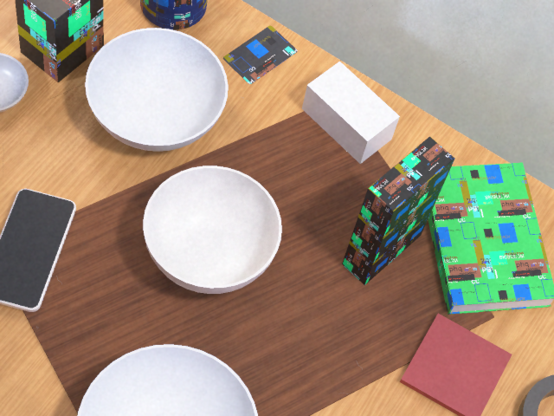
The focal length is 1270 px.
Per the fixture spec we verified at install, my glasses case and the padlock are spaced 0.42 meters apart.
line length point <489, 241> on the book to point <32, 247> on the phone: 0.54 meters
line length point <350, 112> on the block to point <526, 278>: 0.29 meters
